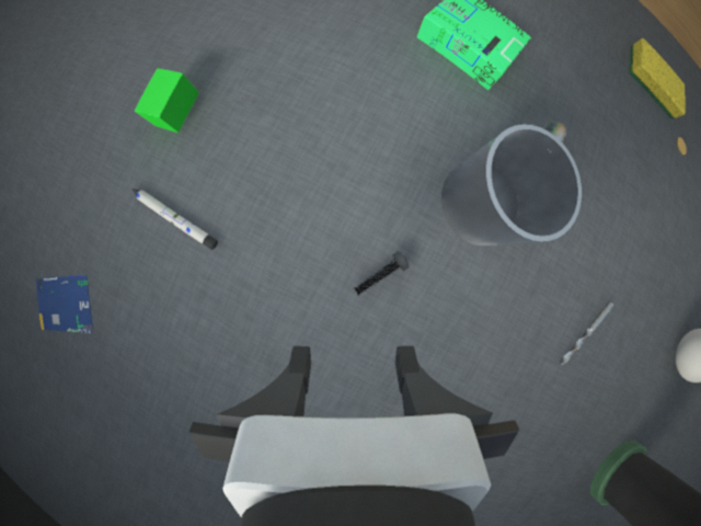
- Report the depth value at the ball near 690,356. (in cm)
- 22.5cm
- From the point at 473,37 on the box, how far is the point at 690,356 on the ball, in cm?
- 41.5cm
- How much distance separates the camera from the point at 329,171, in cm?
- 24.4cm
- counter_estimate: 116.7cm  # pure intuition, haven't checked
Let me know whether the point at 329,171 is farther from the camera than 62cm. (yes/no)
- no
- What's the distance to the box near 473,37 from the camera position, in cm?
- 21.4cm
